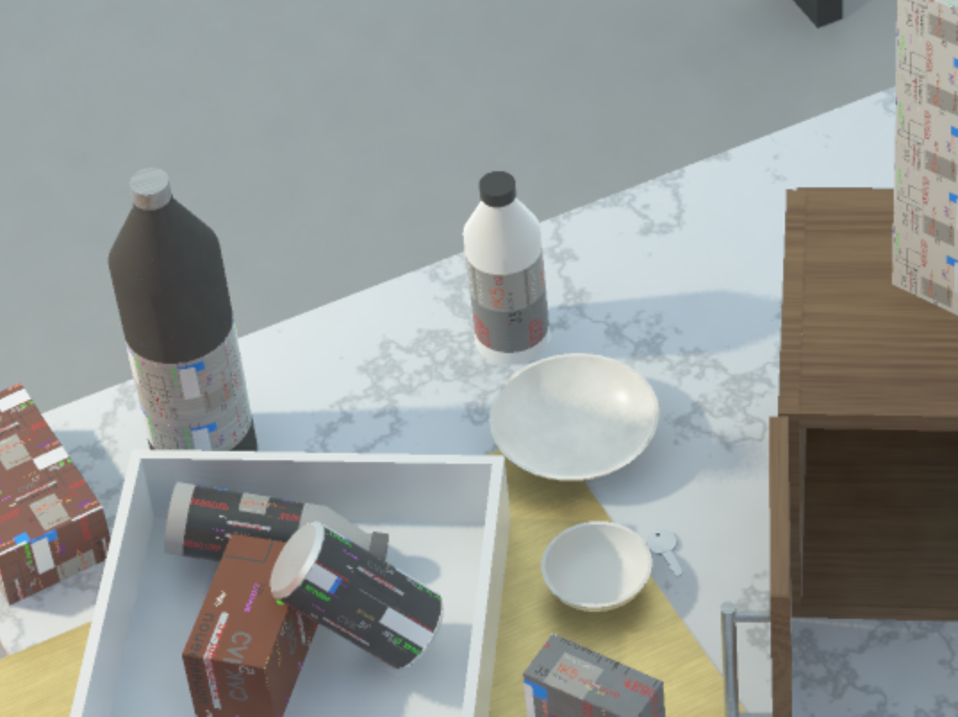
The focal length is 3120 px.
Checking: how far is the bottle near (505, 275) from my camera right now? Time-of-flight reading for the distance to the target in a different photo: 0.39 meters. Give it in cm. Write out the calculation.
Actual span ~ 6.2 cm
Opposite edges: (469, 271), (543, 264)
Span in the image = sqrt((543 - 469)**2 + (271 - 264)**2) = 74 px
Distance = focal length * actual span / span in the image = 3120 * 6.2 / 74 = 261.4 cm
